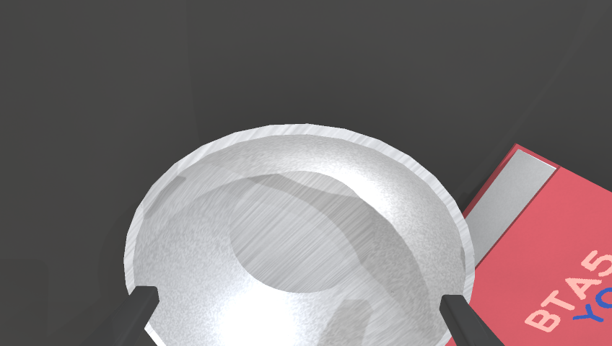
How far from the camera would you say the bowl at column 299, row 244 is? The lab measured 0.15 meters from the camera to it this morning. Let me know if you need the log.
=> 0.15 meters from the camera.
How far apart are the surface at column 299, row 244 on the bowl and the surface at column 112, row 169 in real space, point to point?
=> It comes to 0.09 meters.
